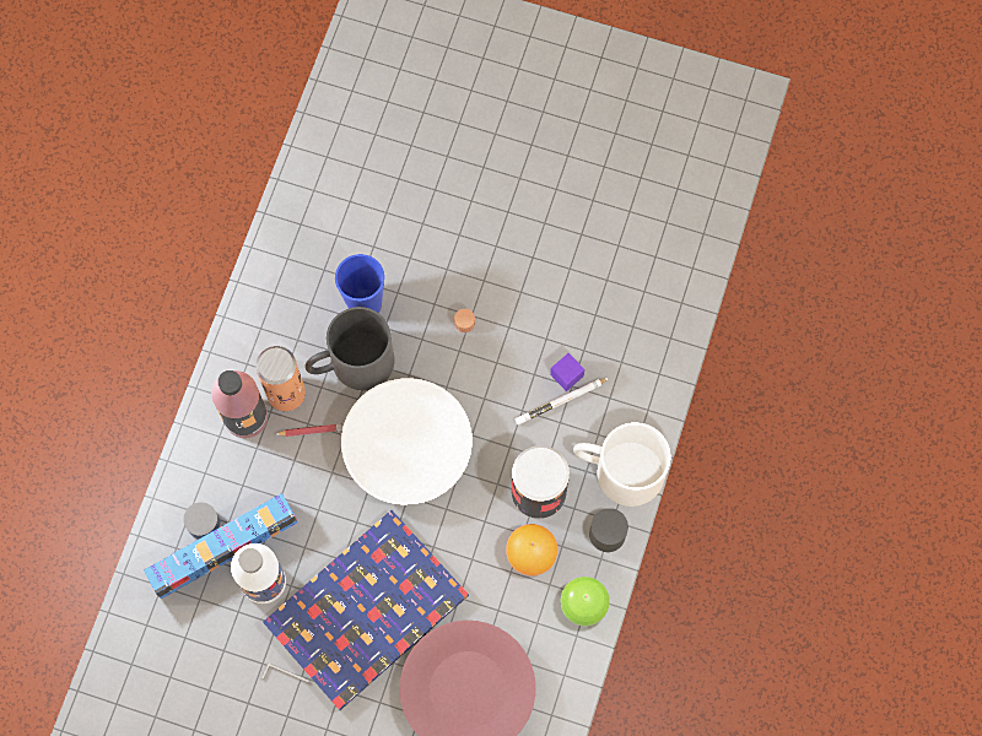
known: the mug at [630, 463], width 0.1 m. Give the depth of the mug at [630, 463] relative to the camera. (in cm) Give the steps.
Real size ≈ 10.0 cm, as given
Endpoints: (599, 482), (662, 436)
Size in pixels = √((662 - 599)² + (482 - 436)²) = 78 px
Focal length ≈ 1880 px
Distance = focal length · real size / size in pixels = 1880 · 10.0 / 78 = 241.0 cm
